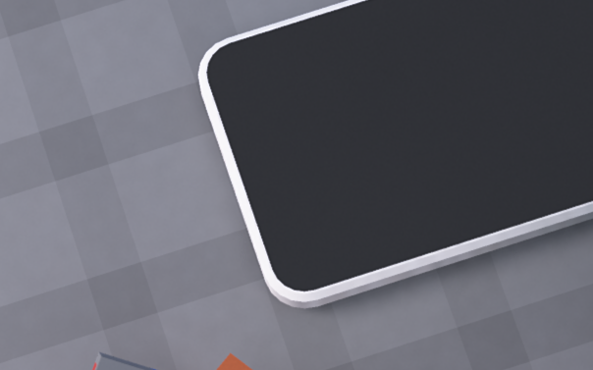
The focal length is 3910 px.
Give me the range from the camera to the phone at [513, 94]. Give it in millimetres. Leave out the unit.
948
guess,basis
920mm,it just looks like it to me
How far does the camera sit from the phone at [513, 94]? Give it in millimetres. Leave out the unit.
948
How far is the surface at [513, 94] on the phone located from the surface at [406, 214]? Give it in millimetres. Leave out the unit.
40
